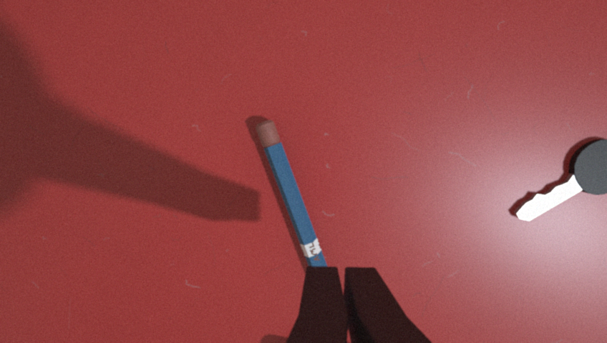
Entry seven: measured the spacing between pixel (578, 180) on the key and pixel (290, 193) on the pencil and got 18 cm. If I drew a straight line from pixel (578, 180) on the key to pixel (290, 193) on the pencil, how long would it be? 18 cm
